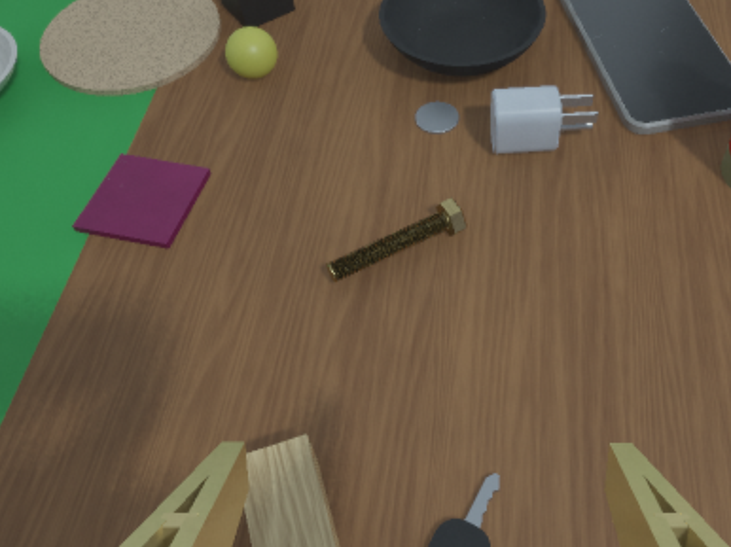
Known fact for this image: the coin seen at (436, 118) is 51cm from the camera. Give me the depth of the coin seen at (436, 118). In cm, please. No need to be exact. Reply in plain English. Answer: The coin seen at (436, 118) has a depth from the camera of 51cm.
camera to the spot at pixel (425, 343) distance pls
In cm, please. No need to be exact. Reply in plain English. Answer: The spot at pixel (425, 343) has a depth from the camera of 41cm.
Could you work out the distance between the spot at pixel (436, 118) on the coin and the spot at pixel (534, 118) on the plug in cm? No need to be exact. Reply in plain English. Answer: The segment joining the spot at pixel (436, 118) on the coin and the spot at pixel (534, 118) on the plug has a length of 8cm.
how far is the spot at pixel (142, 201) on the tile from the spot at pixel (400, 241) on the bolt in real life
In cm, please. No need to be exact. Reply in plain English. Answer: Between the spot at pixel (400, 241) on the bolt and the spot at pixel (142, 201) on the tile, the distance is 17cm.
